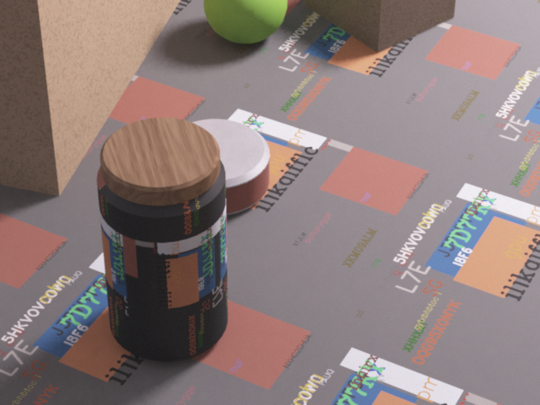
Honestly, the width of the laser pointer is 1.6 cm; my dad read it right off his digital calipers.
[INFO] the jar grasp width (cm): 8
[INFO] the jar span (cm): 16.6
